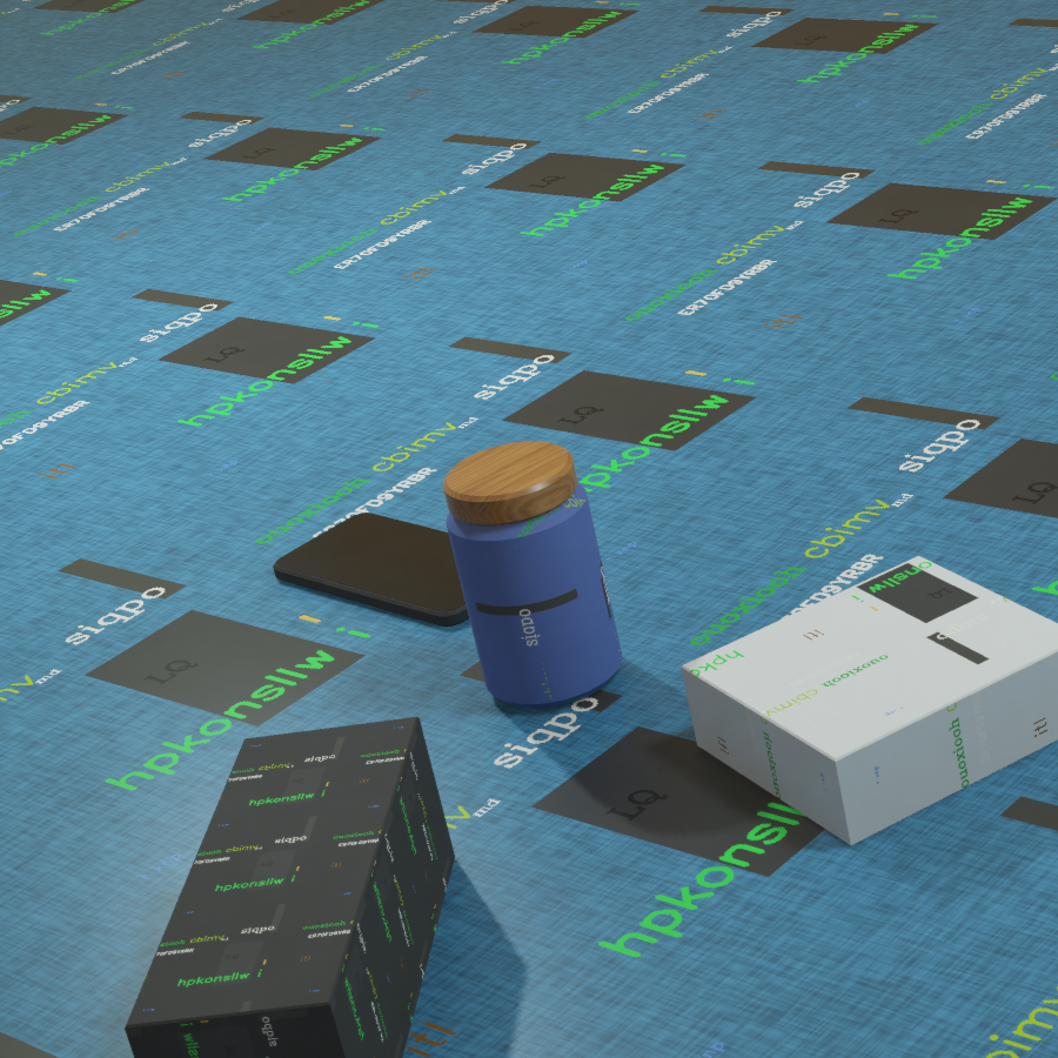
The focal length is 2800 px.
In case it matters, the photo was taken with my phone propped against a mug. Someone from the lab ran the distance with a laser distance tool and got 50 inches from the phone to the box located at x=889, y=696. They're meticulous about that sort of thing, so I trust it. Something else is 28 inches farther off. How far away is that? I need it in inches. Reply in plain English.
That comes to 78 inches.
